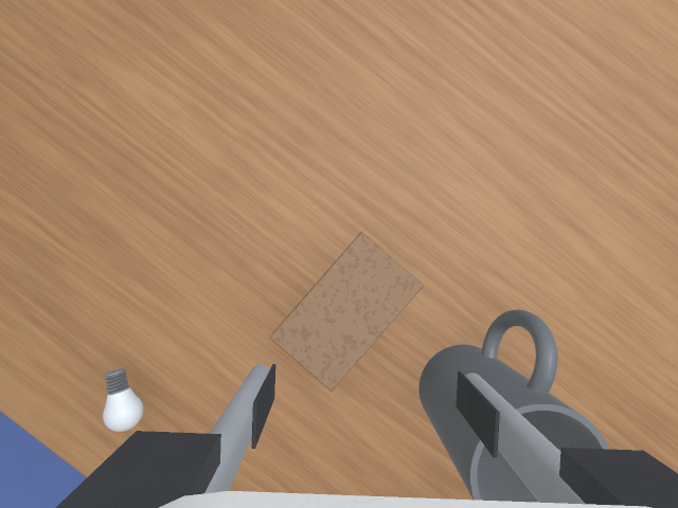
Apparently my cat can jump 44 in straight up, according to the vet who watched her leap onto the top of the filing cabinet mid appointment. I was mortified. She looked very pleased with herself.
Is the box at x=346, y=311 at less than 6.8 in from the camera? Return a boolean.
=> false
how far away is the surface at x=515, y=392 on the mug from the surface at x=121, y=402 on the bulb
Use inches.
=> 9.9 in
